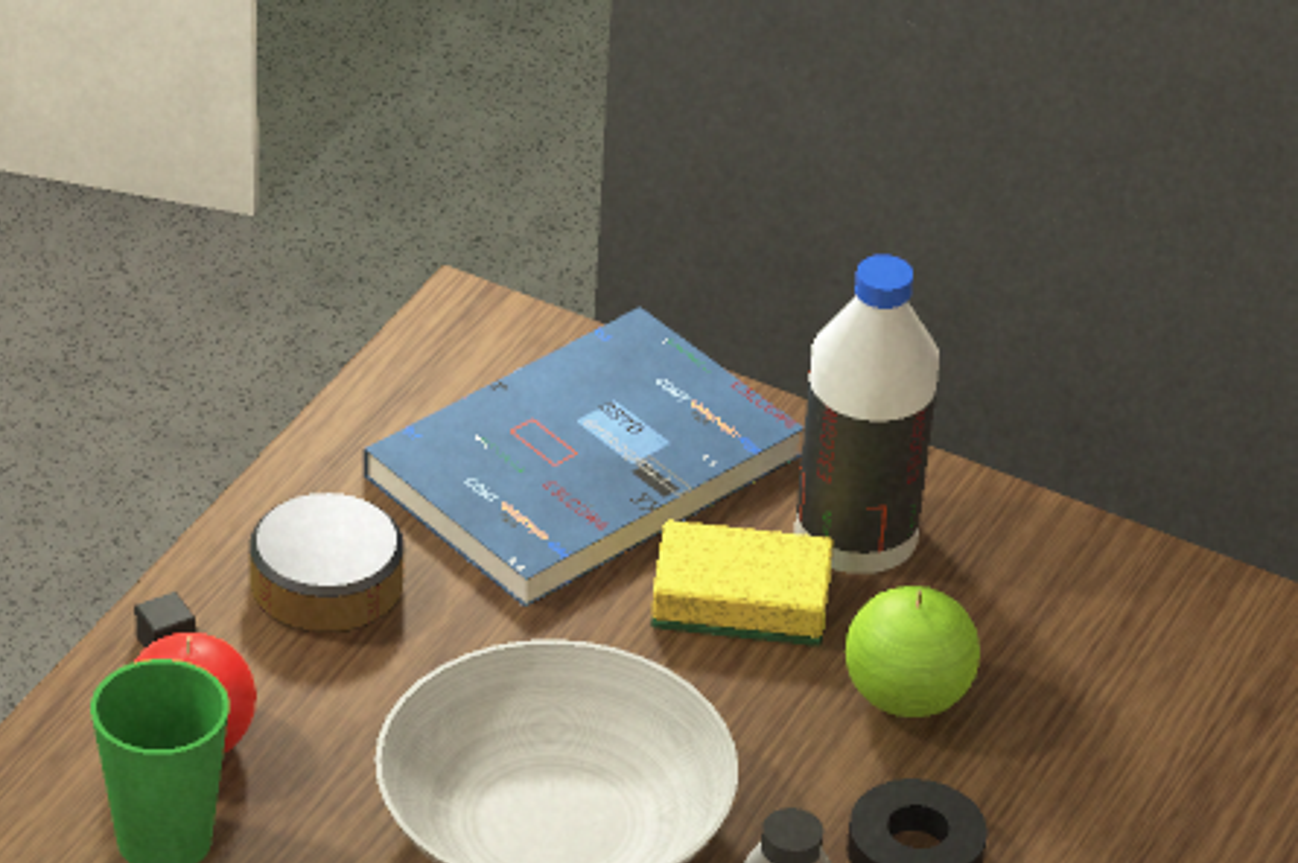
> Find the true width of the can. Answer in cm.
8 centimetres
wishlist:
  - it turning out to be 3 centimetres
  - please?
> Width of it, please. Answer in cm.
8 centimetres
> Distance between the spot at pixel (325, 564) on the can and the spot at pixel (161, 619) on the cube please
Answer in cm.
10 centimetres
